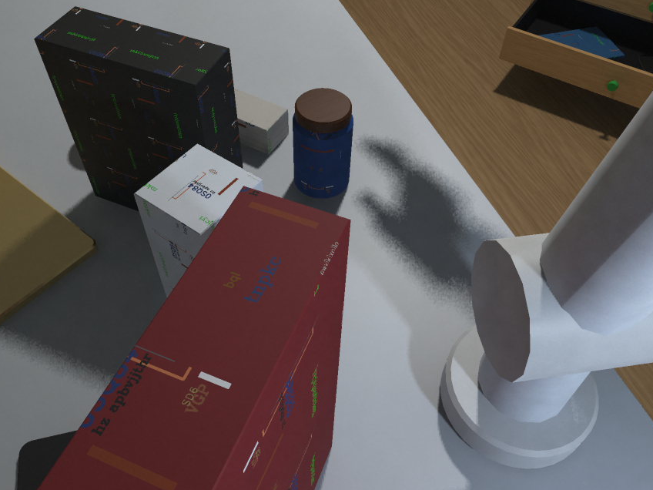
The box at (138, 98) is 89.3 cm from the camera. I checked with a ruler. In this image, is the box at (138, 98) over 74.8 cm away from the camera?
yep
